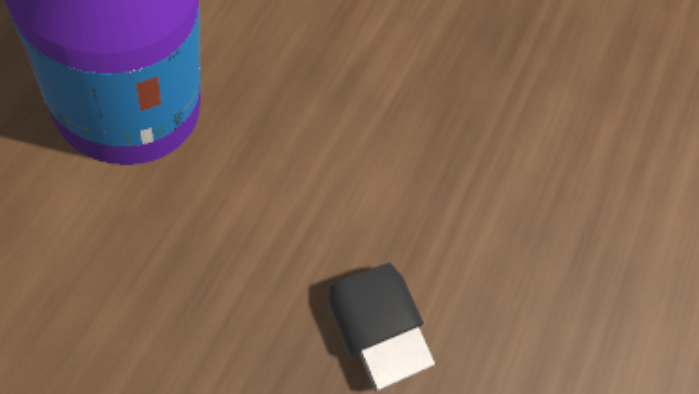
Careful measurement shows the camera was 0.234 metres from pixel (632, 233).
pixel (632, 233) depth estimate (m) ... 0.234
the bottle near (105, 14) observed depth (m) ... 0.156
